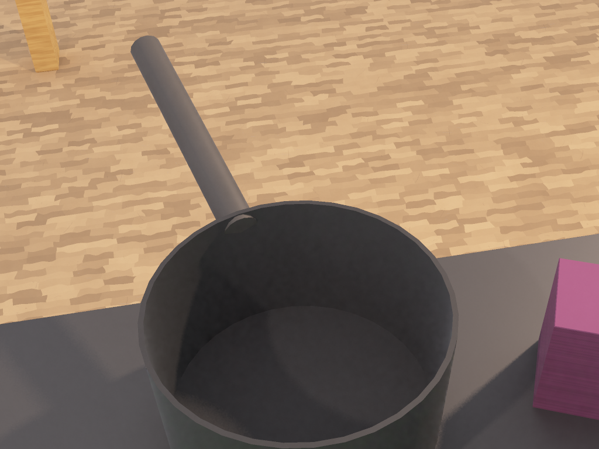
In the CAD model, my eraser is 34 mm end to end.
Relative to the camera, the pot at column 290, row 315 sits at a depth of 581 mm.
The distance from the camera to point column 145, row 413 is 534 mm.
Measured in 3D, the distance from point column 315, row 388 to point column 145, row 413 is 105 mm.
